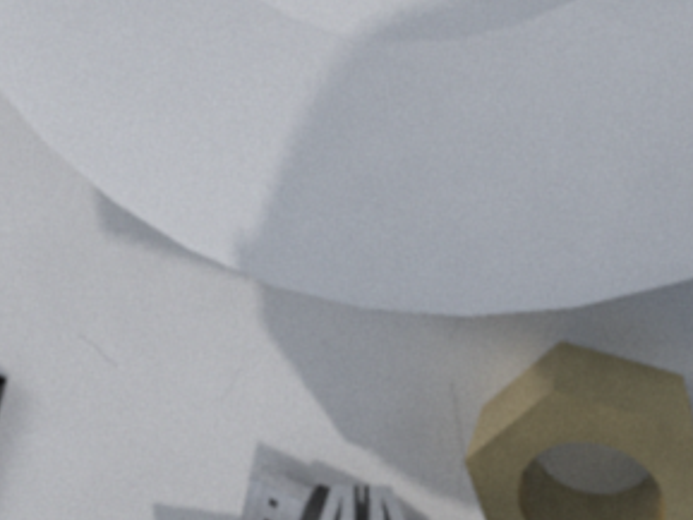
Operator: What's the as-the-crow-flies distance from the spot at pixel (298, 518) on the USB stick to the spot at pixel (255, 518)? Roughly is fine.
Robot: About 1 cm.
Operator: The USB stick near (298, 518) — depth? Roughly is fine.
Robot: About 14 cm.
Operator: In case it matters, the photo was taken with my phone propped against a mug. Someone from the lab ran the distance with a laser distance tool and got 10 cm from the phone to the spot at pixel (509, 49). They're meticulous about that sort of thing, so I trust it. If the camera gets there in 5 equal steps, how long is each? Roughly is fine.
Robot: 2 cm.
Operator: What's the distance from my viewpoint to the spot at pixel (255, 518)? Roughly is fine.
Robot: About 14 cm.
